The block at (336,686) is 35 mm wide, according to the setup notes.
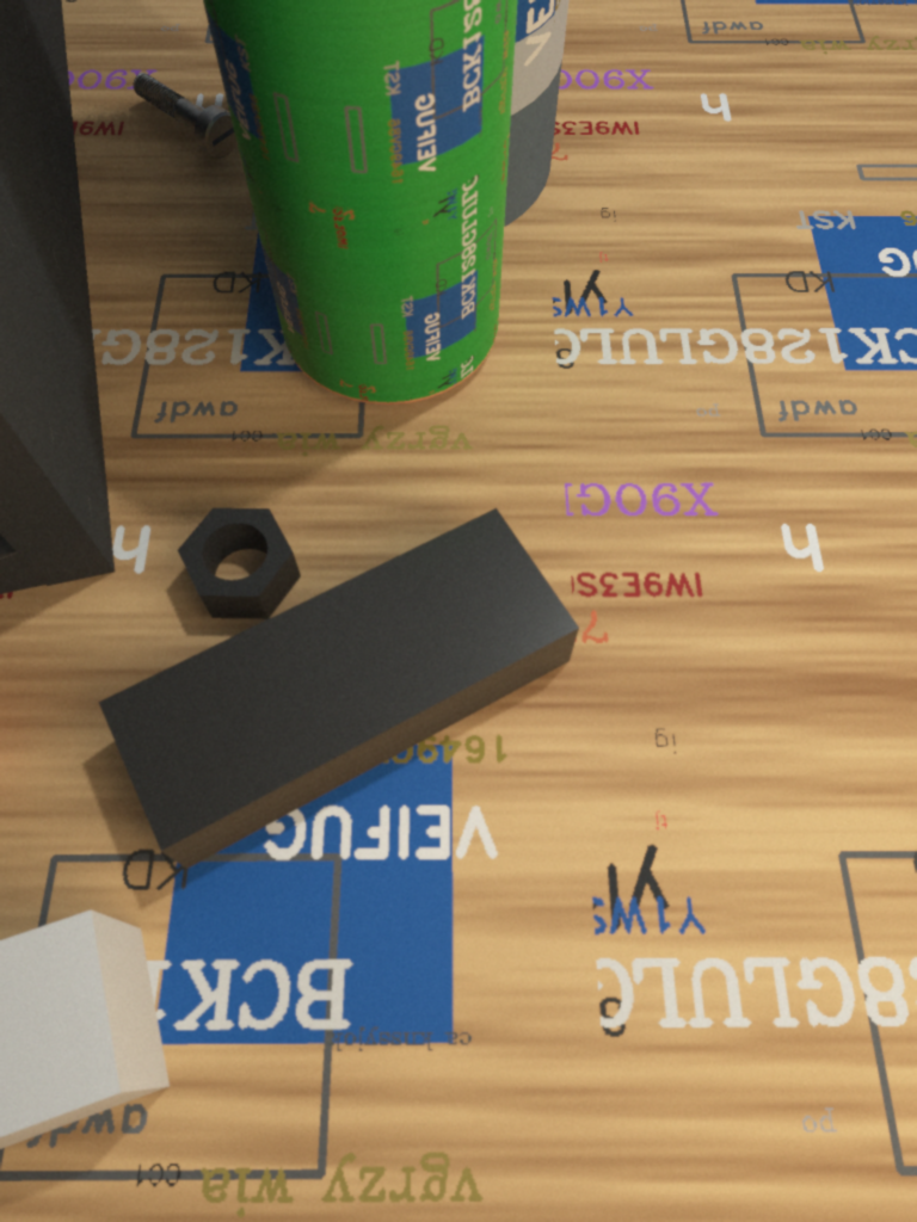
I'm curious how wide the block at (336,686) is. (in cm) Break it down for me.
Physical span = 3.5 cm (your figure)
Answer: 3.5 cm
